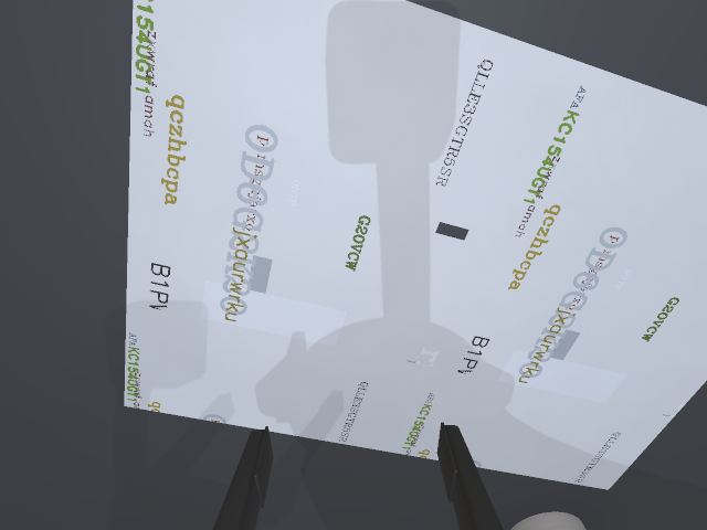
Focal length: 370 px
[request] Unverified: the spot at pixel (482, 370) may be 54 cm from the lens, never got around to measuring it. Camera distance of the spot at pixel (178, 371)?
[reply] Approx. 18.8 cm.
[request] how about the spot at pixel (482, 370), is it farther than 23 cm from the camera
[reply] No.
